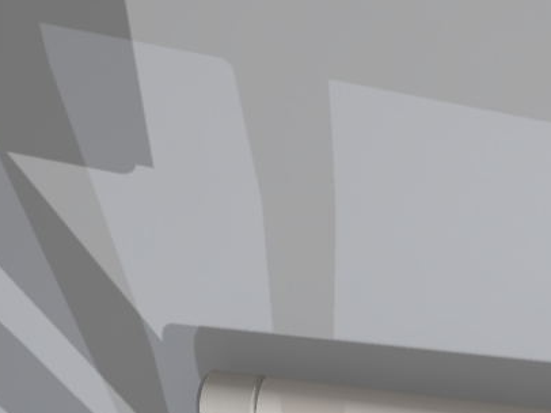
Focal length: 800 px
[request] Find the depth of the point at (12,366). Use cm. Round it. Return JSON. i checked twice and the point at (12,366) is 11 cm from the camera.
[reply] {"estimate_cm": 11}
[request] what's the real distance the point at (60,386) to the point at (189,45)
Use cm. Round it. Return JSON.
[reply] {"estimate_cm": 5}
